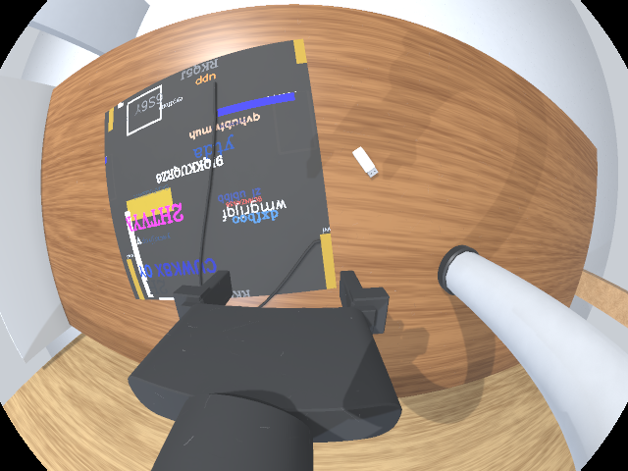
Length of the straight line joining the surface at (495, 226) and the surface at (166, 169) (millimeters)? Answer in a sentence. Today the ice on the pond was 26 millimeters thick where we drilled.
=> The direct distance between the surface at (495, 226) and the surface at (166, 169) works out to 589 mm.
